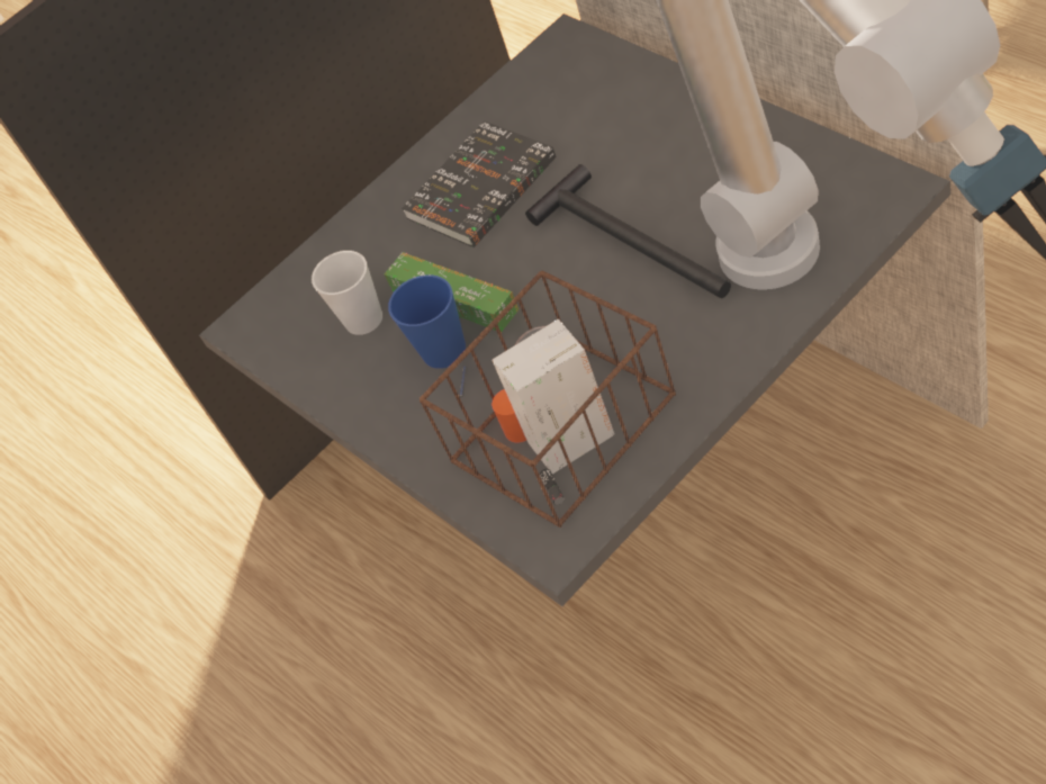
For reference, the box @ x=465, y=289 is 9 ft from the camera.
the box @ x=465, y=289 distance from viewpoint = 9 ft
